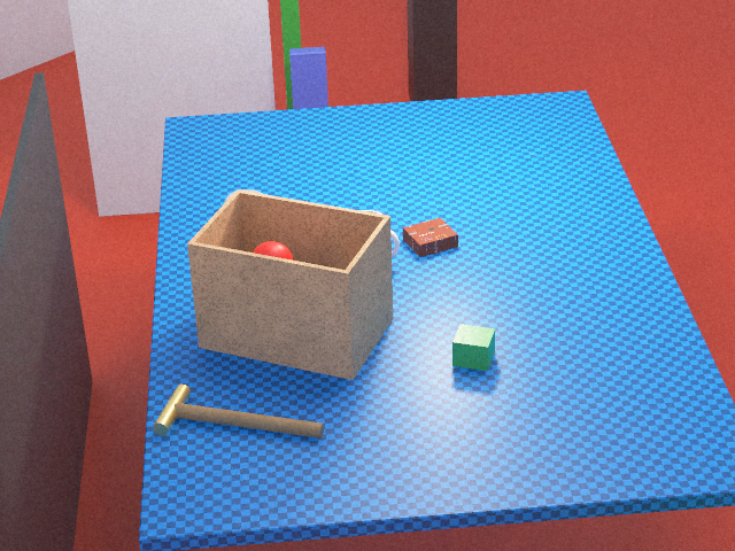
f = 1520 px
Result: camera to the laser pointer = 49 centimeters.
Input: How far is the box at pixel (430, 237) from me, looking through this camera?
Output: around 299 centimeters
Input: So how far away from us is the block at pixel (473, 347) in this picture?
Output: around 264 centimeters
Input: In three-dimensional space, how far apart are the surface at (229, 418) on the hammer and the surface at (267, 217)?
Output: around 42 centimeters
